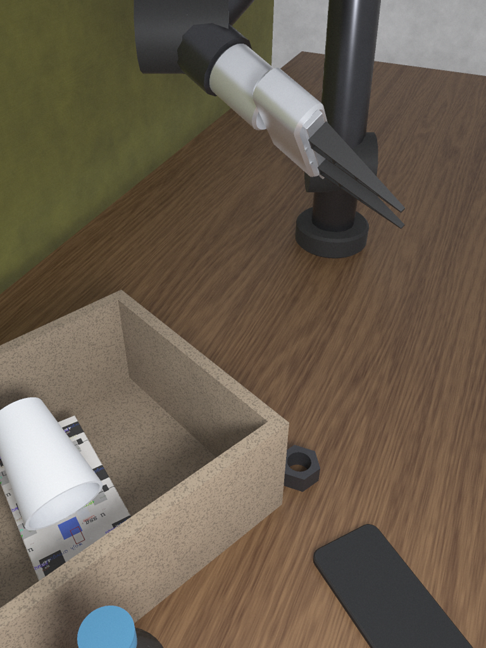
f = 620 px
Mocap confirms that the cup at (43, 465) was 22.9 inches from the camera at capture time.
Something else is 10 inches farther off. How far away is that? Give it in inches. 32.9 inches.
